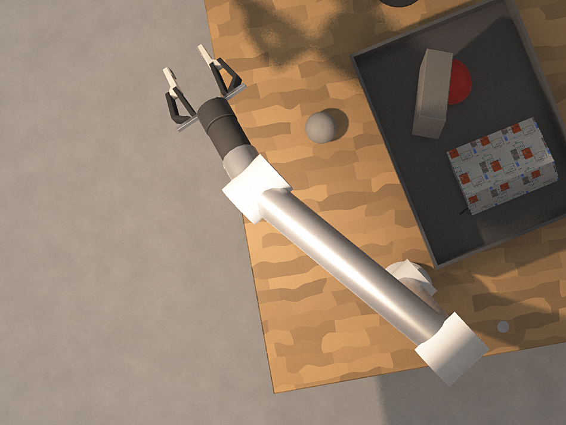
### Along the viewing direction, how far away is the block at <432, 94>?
around 3.88 m

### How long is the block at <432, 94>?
around 0.15 m

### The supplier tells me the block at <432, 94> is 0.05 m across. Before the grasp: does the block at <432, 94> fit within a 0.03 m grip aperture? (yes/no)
no

